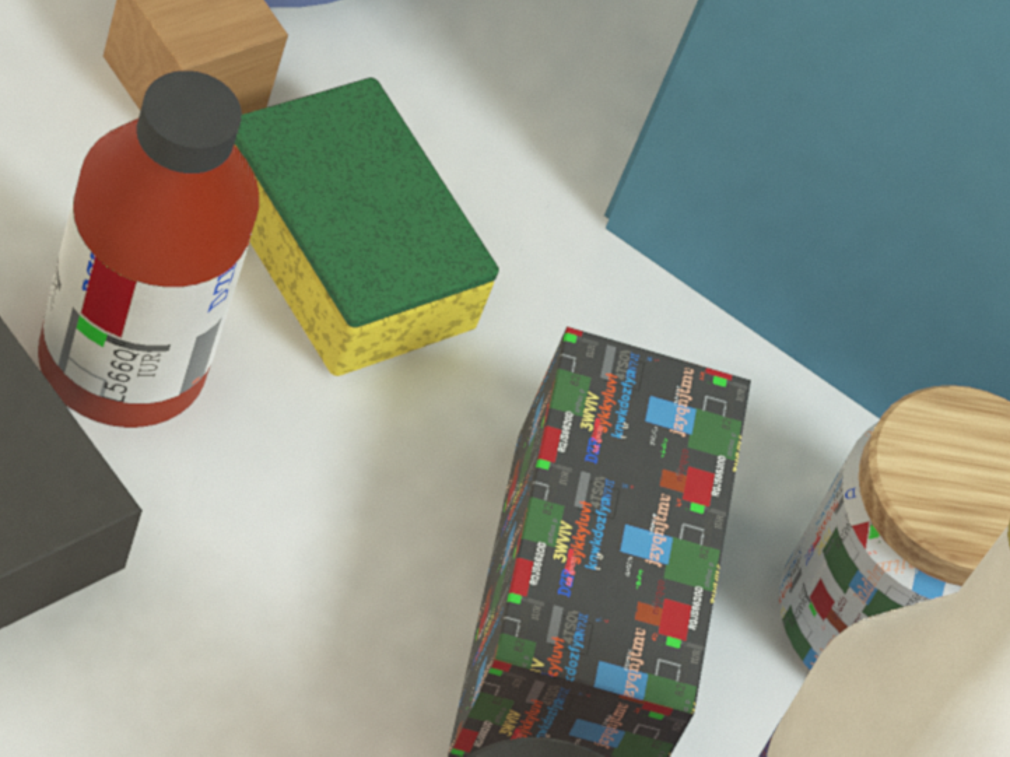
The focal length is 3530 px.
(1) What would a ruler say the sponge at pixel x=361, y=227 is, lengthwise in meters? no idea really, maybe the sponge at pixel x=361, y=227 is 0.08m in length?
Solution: 0.097m or so.
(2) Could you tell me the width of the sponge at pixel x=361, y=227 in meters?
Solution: It measures about 0.067m.
